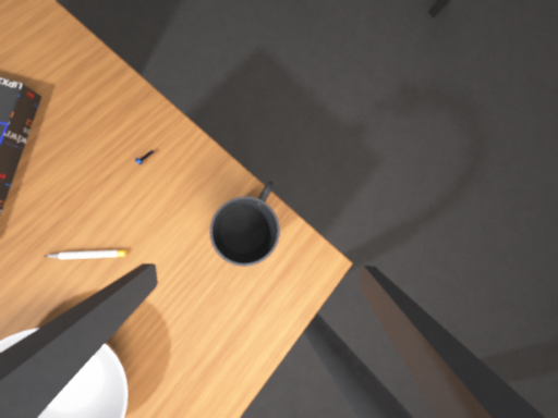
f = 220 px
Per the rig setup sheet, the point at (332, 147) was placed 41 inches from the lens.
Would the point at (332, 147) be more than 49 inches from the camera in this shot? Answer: no
